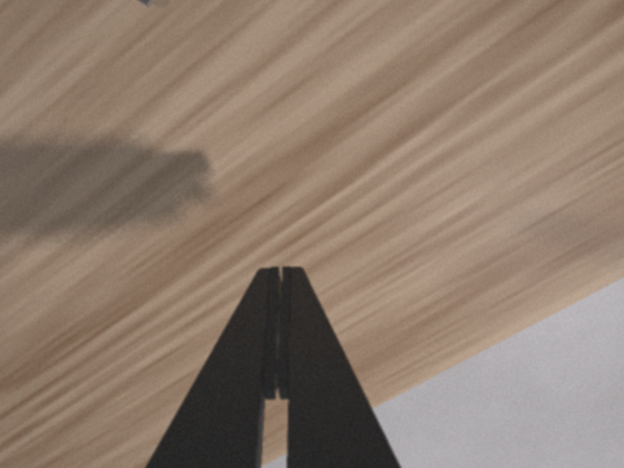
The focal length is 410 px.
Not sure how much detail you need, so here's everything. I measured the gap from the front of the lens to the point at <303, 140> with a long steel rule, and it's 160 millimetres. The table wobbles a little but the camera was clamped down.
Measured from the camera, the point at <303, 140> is 160 millimetres away.
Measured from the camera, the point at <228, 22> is 147 millimetres away.
